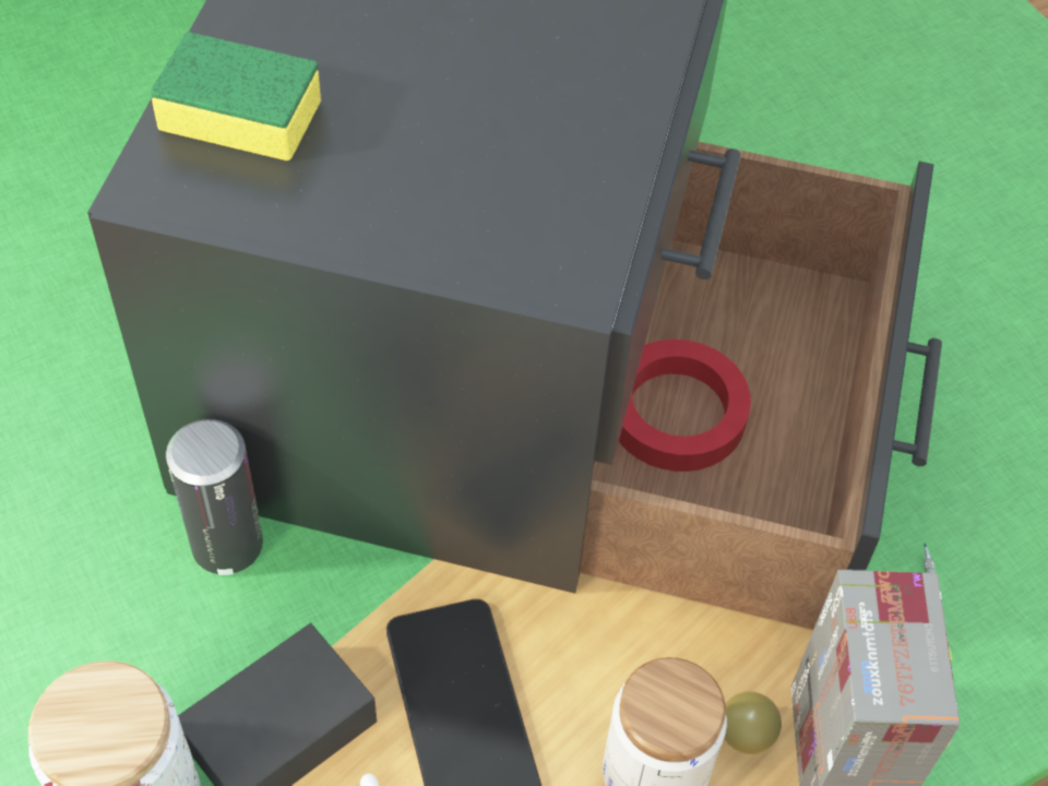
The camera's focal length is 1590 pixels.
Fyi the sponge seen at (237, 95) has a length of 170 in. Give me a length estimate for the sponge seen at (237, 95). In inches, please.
Roughly 3.8 in. The 170 in figure must have the wrong number or unit.
